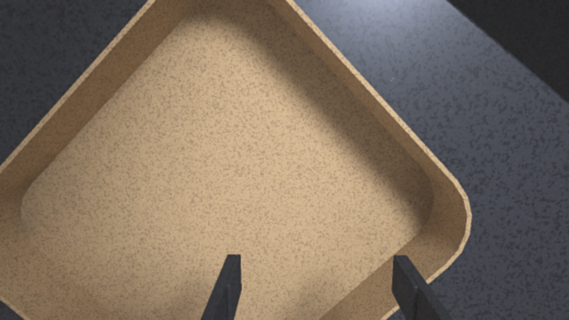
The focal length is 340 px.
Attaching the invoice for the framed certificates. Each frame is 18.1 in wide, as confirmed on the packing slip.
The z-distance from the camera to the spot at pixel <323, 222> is 8.2 in.
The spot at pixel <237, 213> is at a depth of 8.2 in.
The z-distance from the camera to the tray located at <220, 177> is 8 in.
